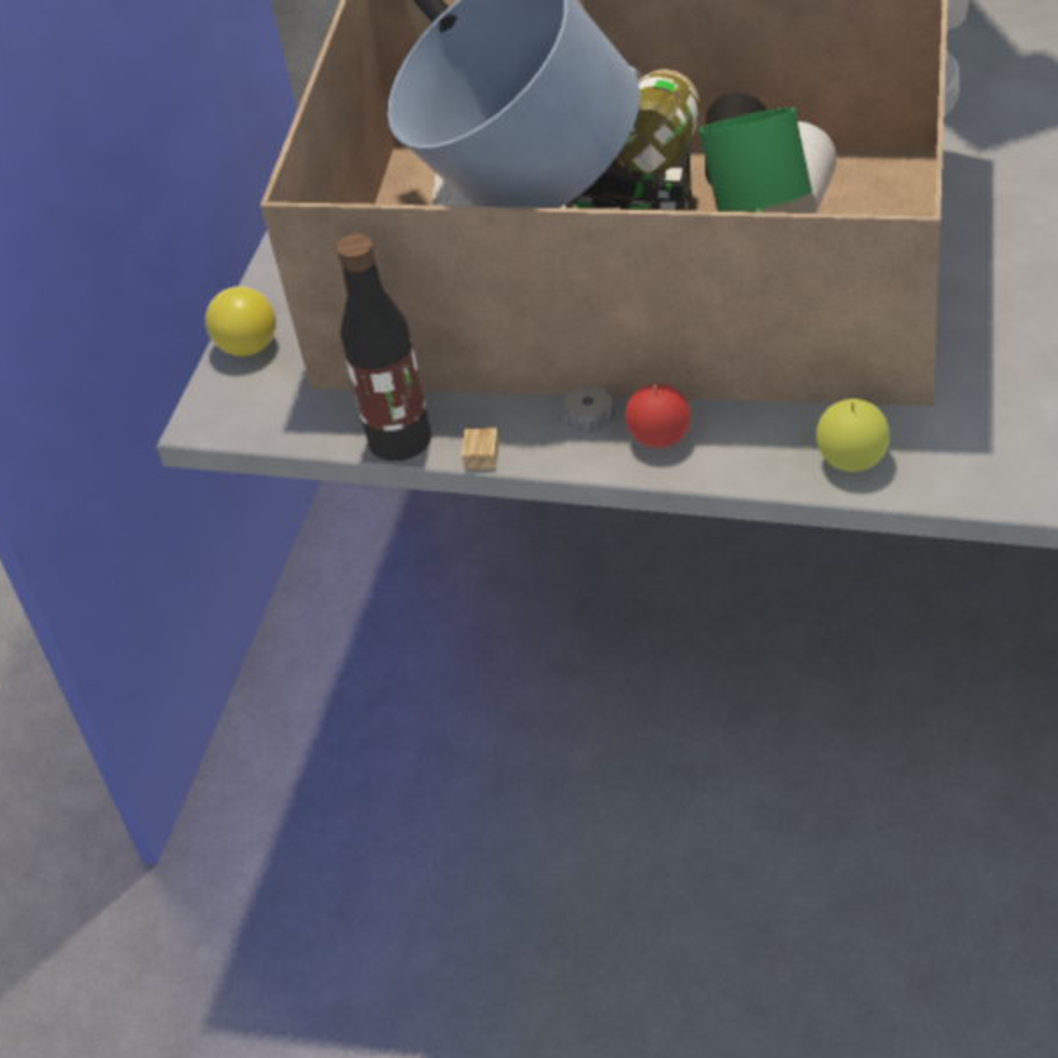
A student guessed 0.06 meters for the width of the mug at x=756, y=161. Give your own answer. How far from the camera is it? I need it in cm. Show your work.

True size ≈ 8.6 cm
Opposite edges: (709, 171), (802, 151)
Size in the image = √((802 - 709)² + (171 - 151)²) = 95 px
Focal length ≈ 2020 px
Distance = focal length × true size / size in the image = 2020 × 8.6 / 95 = 182.9 cm
